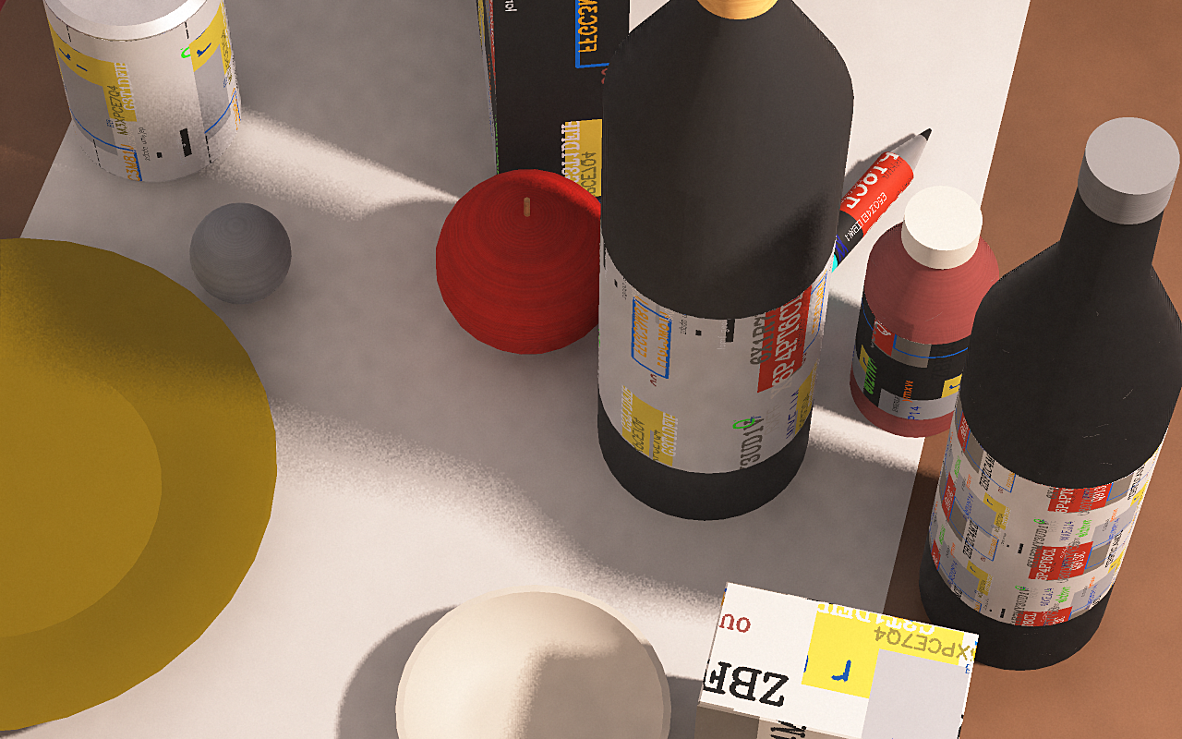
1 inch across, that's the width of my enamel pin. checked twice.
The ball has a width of 1.7 inches.
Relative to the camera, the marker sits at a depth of 50.6 inches.
